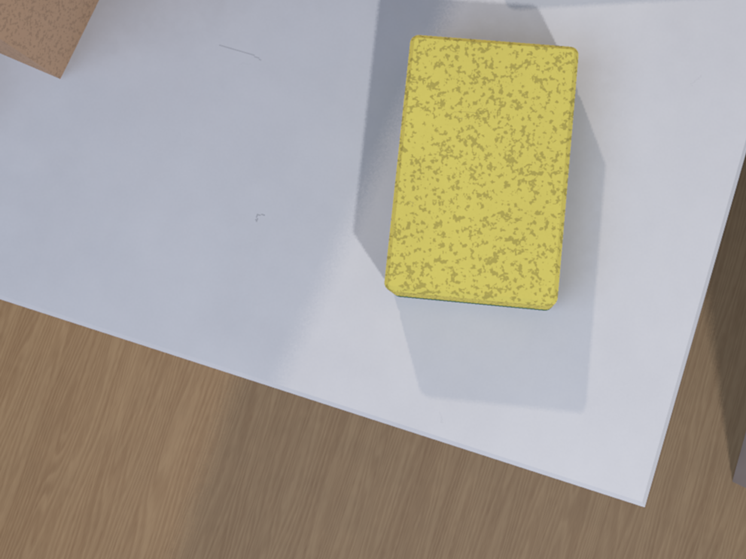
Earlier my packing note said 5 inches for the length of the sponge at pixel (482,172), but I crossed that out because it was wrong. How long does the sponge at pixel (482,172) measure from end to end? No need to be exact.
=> Roughly 4 inches.
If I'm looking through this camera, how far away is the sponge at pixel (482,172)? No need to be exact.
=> Roughly 14 inches.
